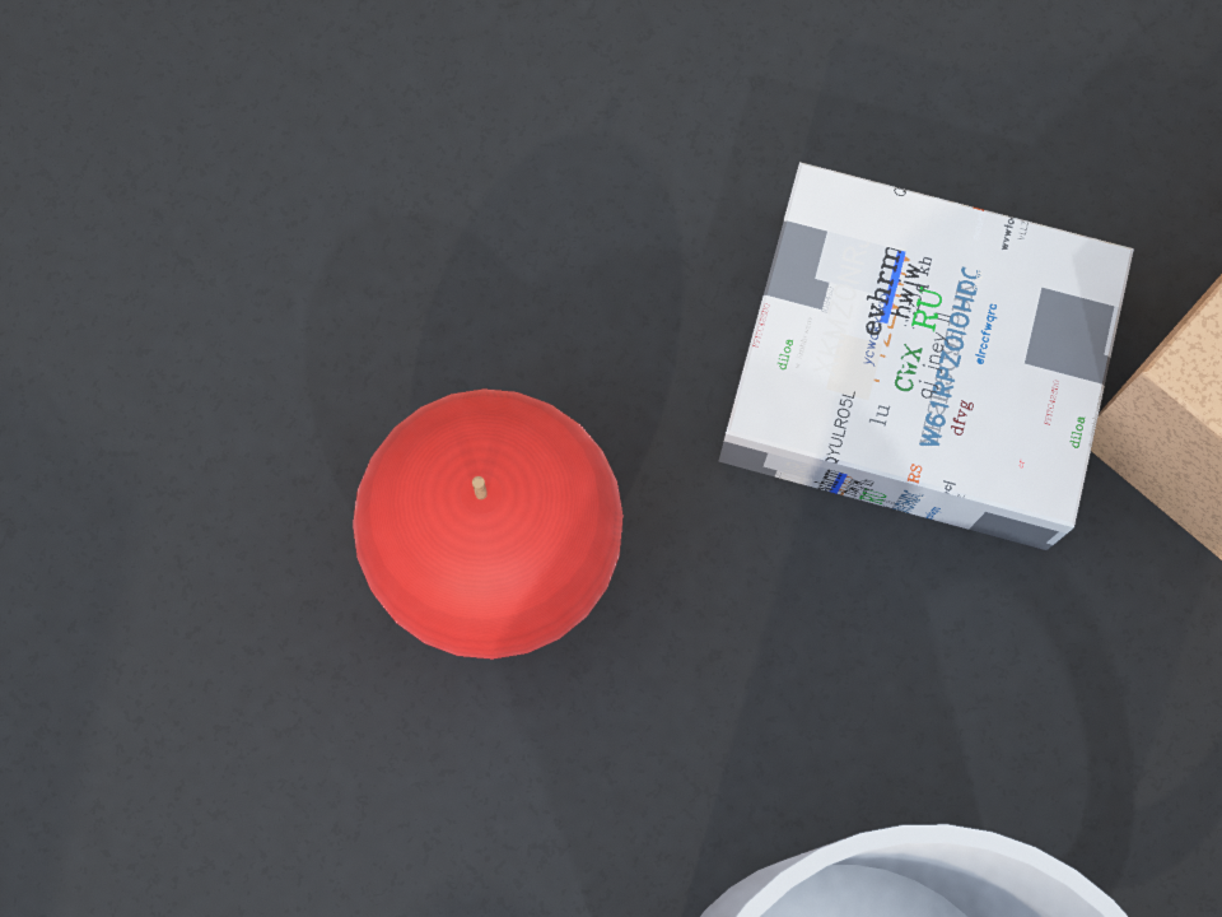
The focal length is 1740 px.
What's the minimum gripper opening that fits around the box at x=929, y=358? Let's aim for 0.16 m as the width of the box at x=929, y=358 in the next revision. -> 0.083 m.
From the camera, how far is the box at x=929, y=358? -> 0.411 m.
